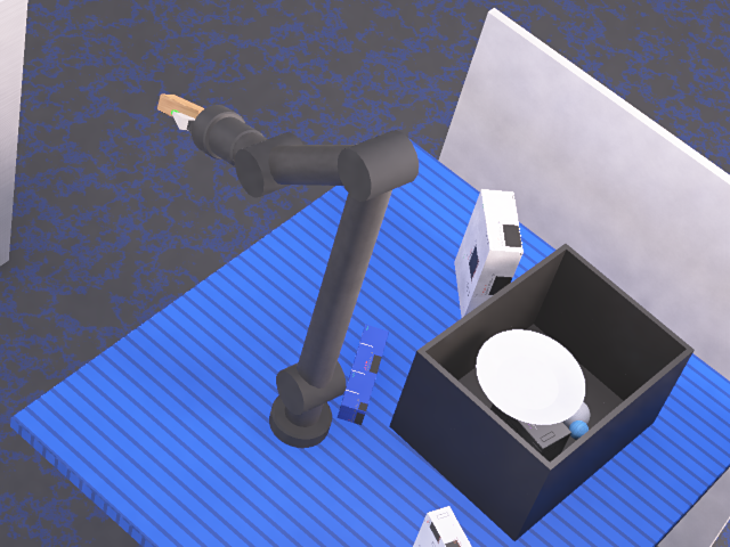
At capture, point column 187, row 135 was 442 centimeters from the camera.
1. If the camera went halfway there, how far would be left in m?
2.21
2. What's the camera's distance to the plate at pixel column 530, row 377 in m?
2.92
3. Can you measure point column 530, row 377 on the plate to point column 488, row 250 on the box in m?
0.25
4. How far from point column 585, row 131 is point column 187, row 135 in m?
1.34
